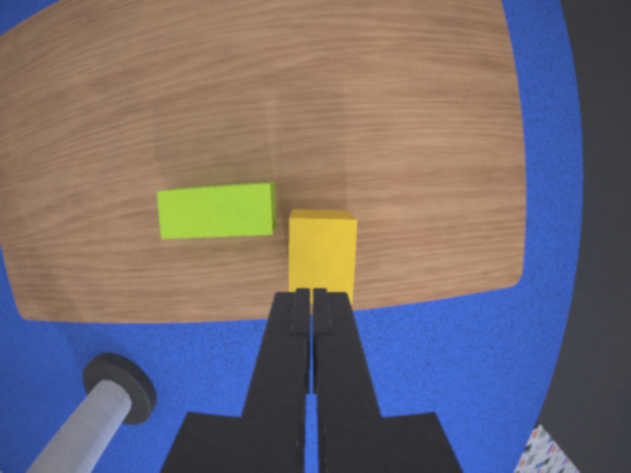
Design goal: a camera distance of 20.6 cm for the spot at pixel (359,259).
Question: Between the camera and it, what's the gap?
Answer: ~27 cm.

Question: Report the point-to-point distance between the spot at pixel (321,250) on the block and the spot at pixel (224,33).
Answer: ~19.7 cm.

